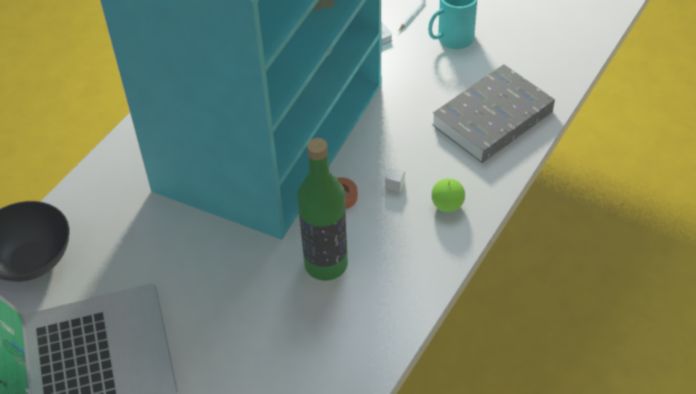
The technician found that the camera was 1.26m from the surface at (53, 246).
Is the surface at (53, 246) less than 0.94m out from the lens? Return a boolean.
false
